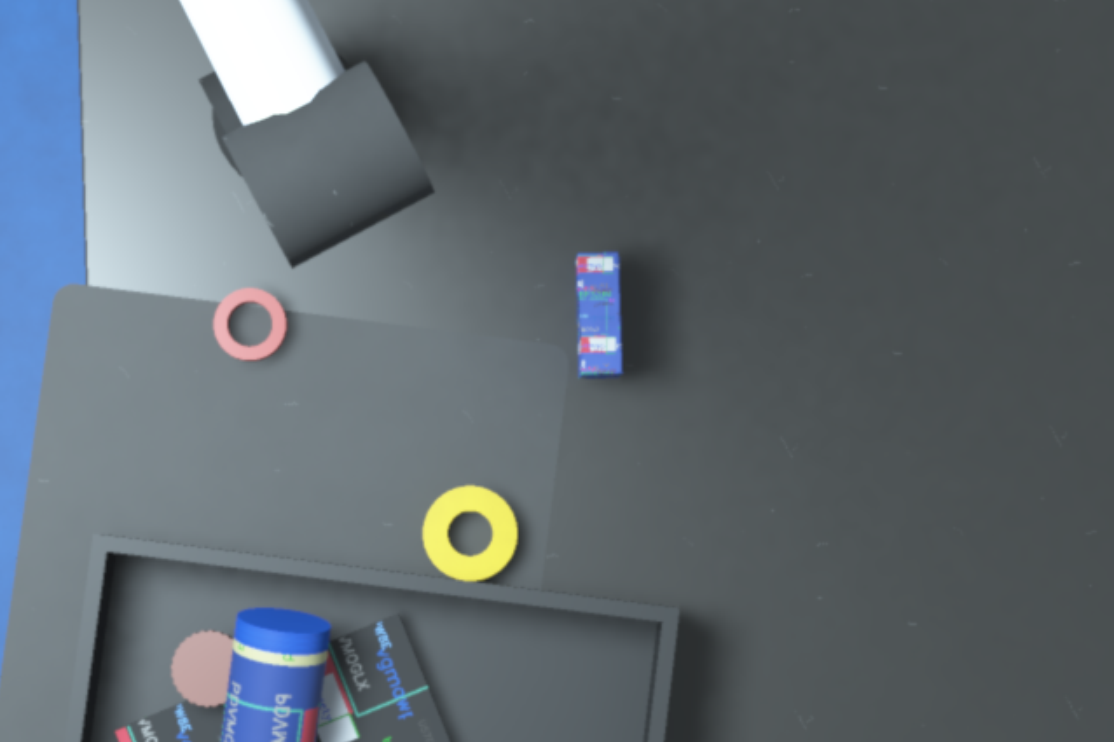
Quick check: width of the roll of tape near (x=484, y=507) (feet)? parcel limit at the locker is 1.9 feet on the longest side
0.2 feet
